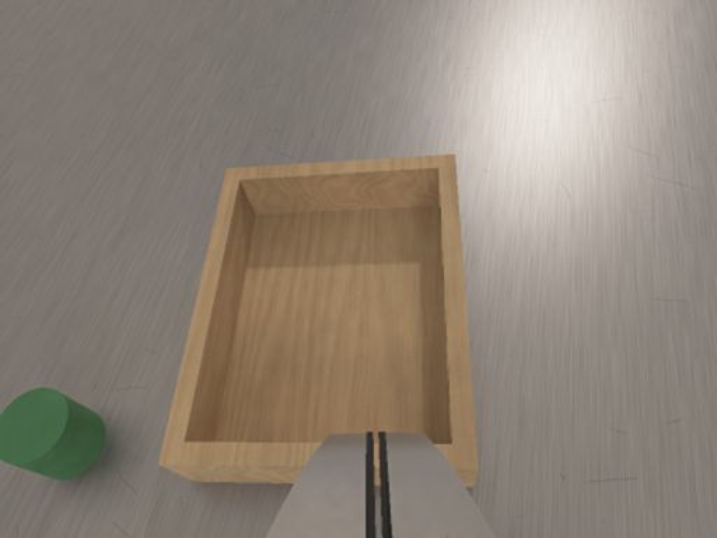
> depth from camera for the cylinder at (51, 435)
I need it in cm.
19.6 centimetres
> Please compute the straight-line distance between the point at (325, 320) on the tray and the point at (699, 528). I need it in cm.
15.2 centimetres
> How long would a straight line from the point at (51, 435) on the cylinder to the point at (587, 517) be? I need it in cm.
19.2 centimetres
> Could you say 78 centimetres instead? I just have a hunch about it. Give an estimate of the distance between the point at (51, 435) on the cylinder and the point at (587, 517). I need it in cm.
19.2 centimetres
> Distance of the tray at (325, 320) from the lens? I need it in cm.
23.3 centimetres
